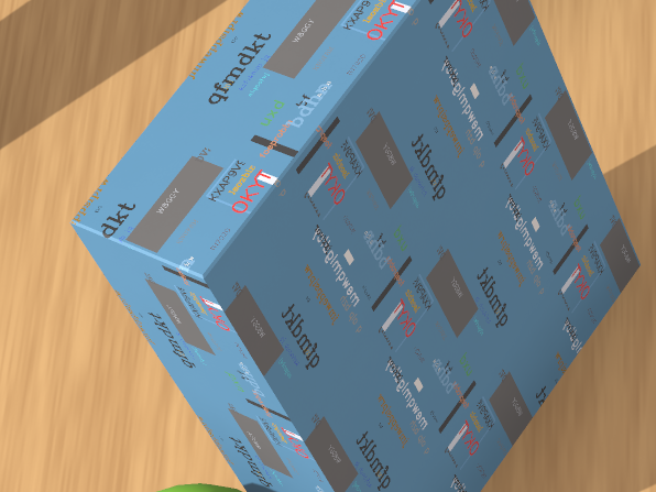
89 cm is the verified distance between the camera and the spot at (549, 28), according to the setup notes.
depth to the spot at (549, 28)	89 cm.
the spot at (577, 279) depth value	79.8 cm.
